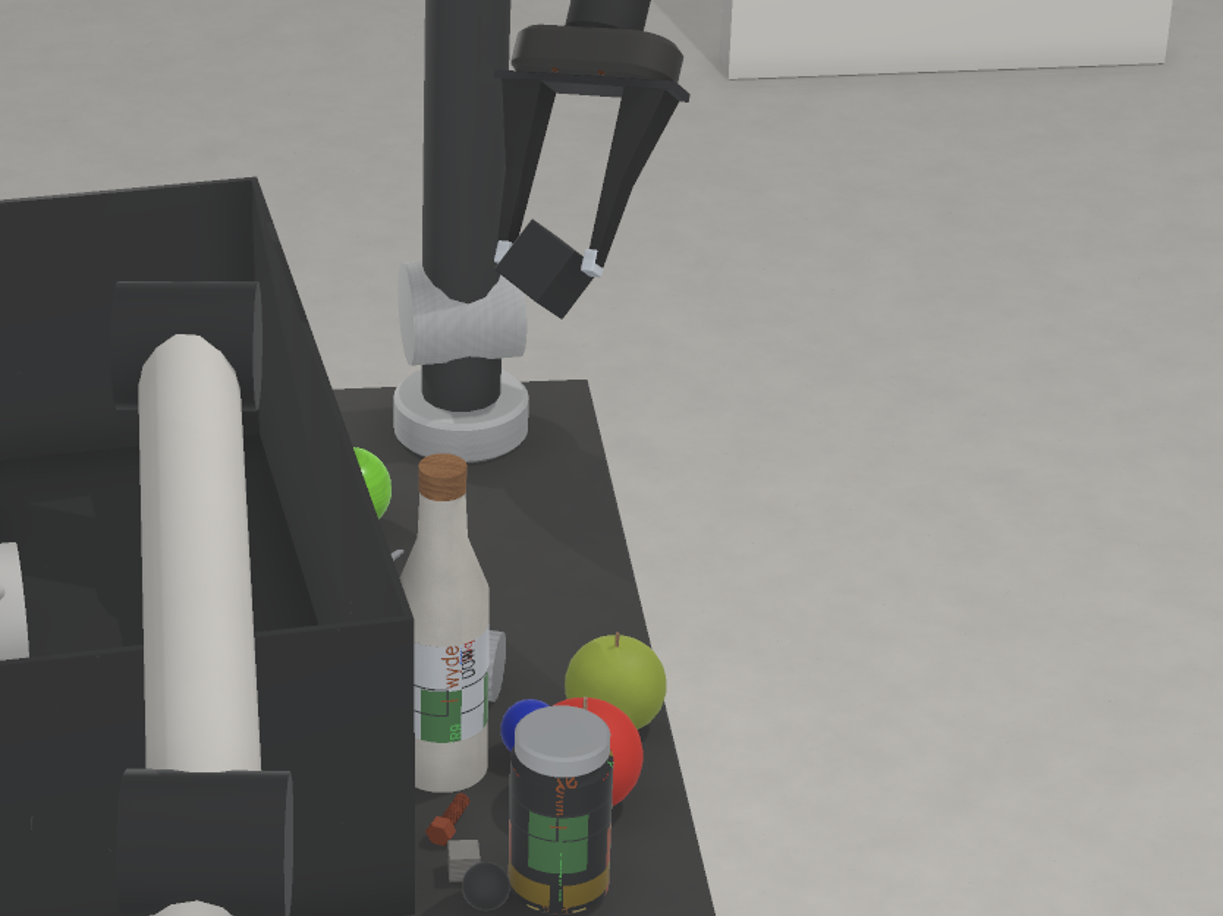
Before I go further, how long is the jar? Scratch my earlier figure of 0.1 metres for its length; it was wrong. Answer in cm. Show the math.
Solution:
Distance ≈ 199.5 cm
Opposite edges: (557, 914), (563, 707)
Span in pixels = √((563 − 557)² + (914 − 707)²) = 207 px
Focal length ≈ 3260 px
Real span = distance × span in pixels ÷ focal length = 199.5 × 207 ÷ 3260 = 12.7 cm
